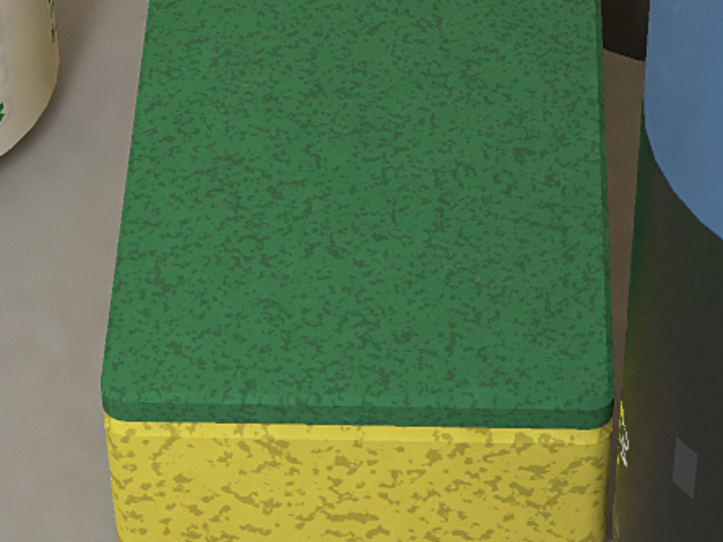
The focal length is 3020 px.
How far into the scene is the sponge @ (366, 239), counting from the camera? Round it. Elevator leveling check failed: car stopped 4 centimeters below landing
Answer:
The sponge @ (366, 239) sits about 43 centimeters away.
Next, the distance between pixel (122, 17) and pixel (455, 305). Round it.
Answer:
About 12 centimeters, straight-line.
